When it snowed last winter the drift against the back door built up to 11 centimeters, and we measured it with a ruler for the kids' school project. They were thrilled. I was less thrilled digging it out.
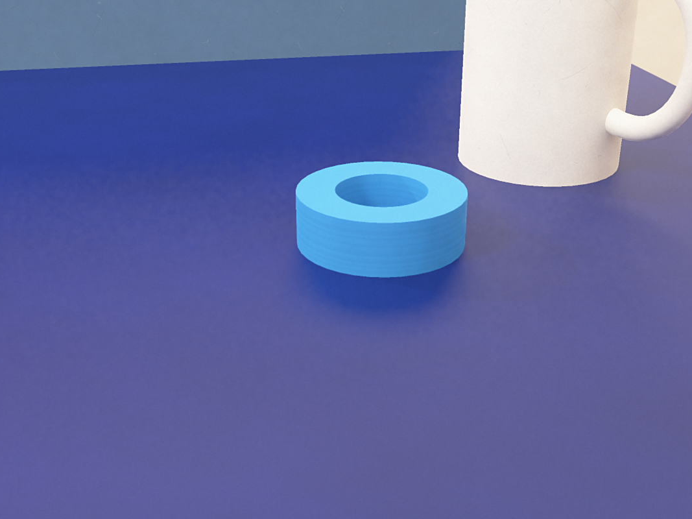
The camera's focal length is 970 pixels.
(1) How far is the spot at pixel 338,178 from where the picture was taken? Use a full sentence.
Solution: The z-distance from the camera to the spot at pixel 338,178 is 34.1 centimeters.
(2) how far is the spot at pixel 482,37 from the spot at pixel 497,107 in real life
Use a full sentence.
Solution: The segment joining the spot at pixel 497,107 and the spot at pixel 482,37 has a length of 2.8 centimeters.
